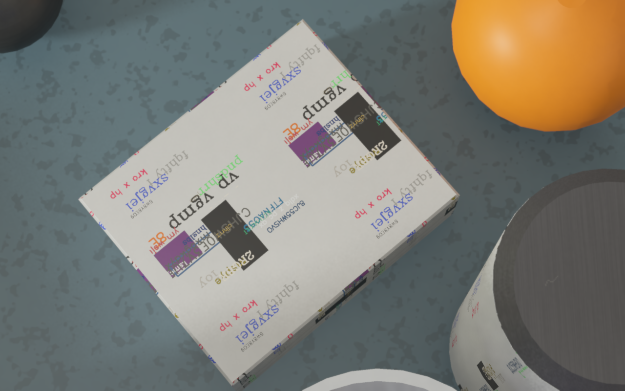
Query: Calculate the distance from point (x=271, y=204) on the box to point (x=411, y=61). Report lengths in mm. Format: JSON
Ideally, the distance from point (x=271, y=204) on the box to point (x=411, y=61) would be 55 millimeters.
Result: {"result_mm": 76}
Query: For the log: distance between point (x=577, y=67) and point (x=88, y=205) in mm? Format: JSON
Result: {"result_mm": 151}
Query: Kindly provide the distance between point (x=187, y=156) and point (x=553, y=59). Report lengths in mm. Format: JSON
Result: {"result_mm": 113}
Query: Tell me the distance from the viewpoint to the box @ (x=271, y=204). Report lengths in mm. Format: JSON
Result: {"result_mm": 417}
